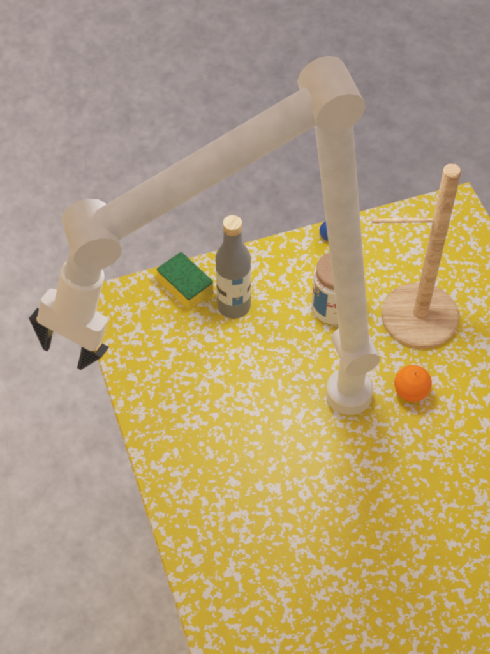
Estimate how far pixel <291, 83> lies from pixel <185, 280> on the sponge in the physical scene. 147 cm
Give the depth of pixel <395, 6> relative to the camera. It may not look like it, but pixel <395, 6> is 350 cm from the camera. 350 cm
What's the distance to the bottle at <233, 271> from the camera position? 188 cm
